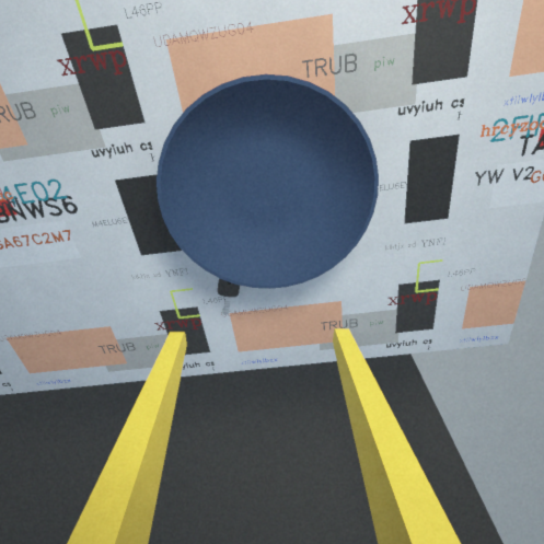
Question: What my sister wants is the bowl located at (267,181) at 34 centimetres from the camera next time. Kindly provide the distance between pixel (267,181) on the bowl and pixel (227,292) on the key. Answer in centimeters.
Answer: Estimated: 11.9 centimetres.

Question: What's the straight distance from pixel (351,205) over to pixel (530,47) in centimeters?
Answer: They're about 16.3 centimetres apart.

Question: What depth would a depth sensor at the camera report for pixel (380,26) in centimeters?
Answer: Somewhere near 24.6 centimetres.

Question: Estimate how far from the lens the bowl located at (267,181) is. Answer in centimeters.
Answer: It's 29.7 centimetres away.

